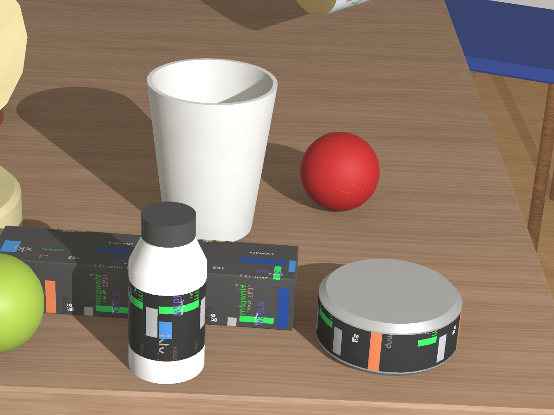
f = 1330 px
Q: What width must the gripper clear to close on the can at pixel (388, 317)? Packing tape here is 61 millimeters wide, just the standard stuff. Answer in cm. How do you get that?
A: Distance from the camera ~ 77.3 cm
Endpoints: (317, 309), (459, 324)
Size in pixels = sqrt((459 - 317)**2 + (324 - 309)**2) = 143 px
True size = distance from the camera * size in pixels / focal length = 77.3 * 143 / 1330 = 8.3 cm
